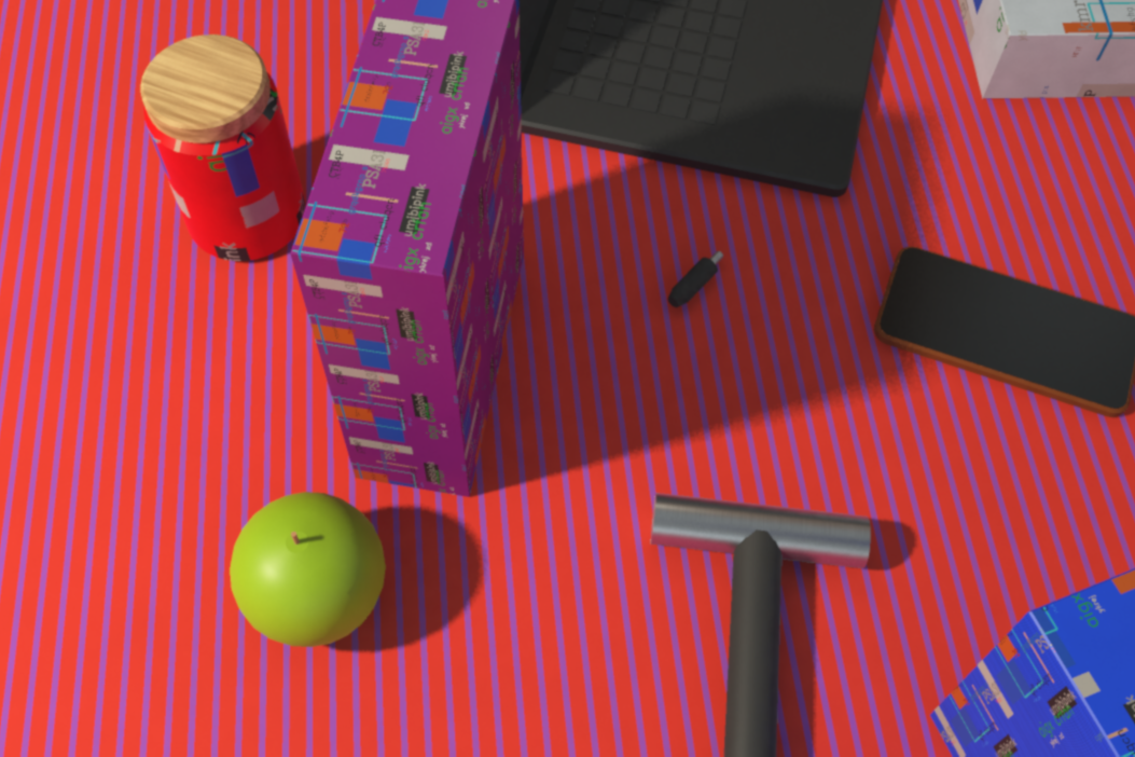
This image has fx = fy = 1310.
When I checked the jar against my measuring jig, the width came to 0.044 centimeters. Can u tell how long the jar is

approx. 14 centimeters

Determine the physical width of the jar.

That 0.044 centimeters doesn't fit this picture. I'd estimate 7 centimeters.

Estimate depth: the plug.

approx. 77 centimeters

